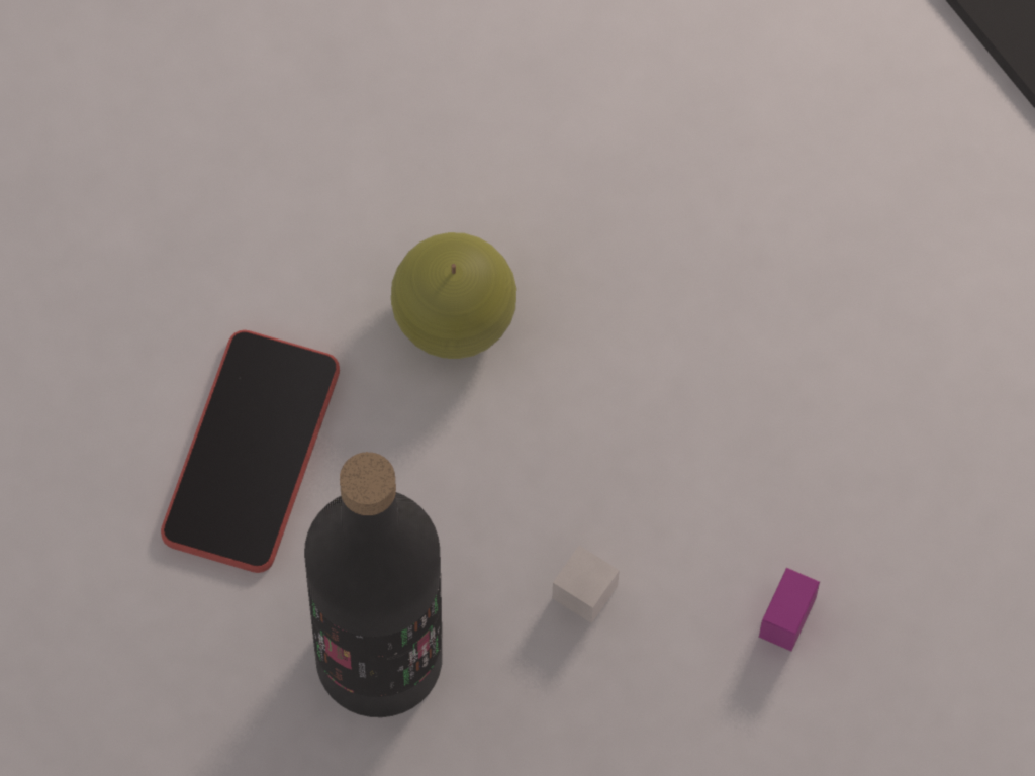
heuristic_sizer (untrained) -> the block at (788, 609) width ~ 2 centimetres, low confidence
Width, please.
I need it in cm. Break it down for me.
Distance from the camera ~ 251.9 cm
Opposite edges: (771, 601), (807, 617)
Apparent size = sqrt((807 - 771)**2 + (617 - 601)**2) = 39 px
Focal length ~ 4240 px
Physical size = distance from the camera * apparent size / focal length = 251.9 * 39 / 4240 = 2.3 cm
